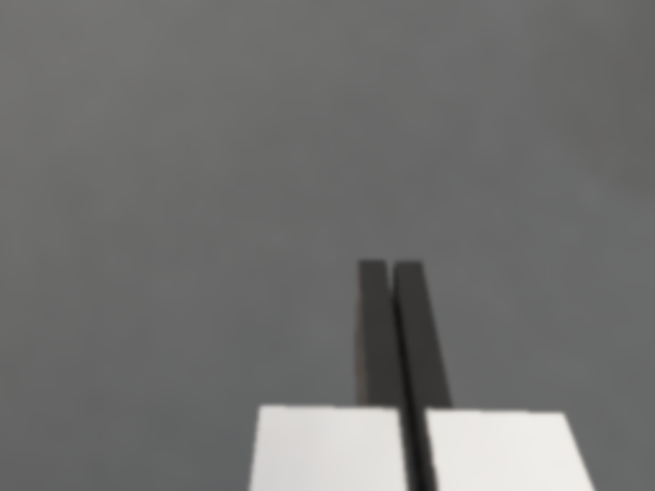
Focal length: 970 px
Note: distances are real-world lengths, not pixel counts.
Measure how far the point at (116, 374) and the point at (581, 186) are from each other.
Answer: ~148mm
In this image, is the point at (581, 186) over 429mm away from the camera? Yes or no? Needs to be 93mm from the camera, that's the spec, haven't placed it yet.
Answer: no
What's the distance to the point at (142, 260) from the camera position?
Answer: ~259mm
